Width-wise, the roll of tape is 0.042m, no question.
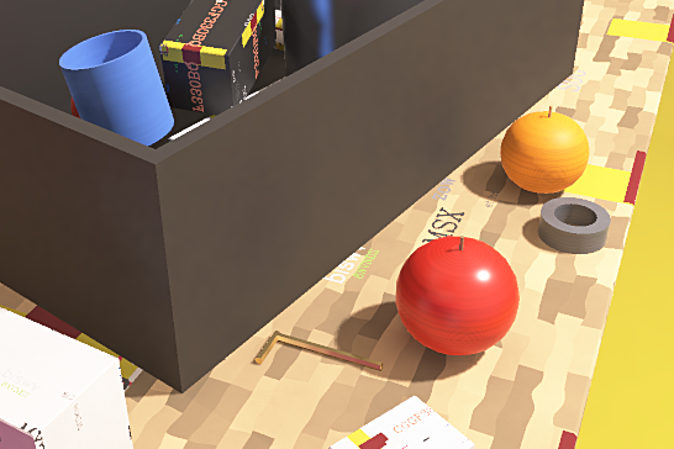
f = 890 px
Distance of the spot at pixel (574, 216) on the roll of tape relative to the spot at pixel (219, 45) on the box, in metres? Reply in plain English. 0.275m
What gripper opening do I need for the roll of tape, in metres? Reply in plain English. 0.042m wide.
